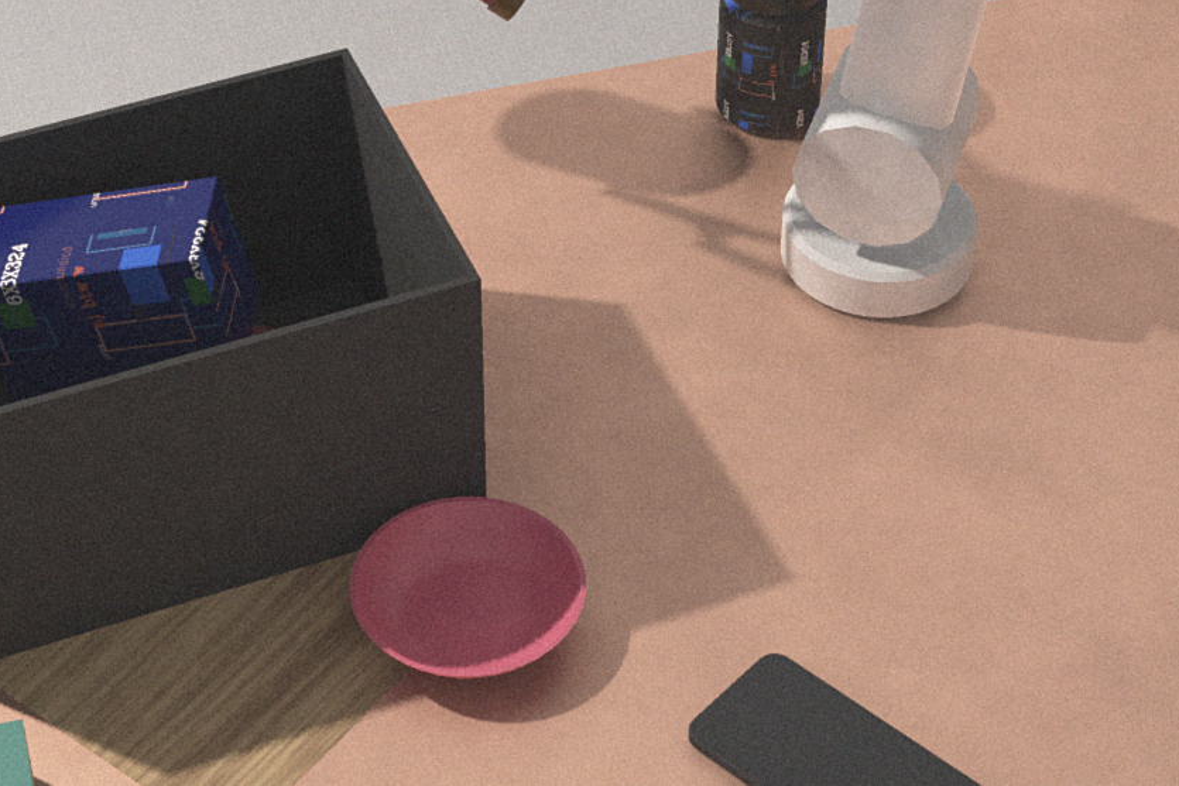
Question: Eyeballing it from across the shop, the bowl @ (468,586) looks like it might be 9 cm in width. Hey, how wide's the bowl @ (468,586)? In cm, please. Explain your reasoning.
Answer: Distance from the camera ≈ 154.1 cm
Edge pixels: (350, 587), (585, 587)
Size in pixels = 585 - 350 = 235 px
Focal length ≈ 3010 px
Physical size = distance from the camera × size in pixels / focal length = 154.1 × 235 / 3010 = 12.0 cm
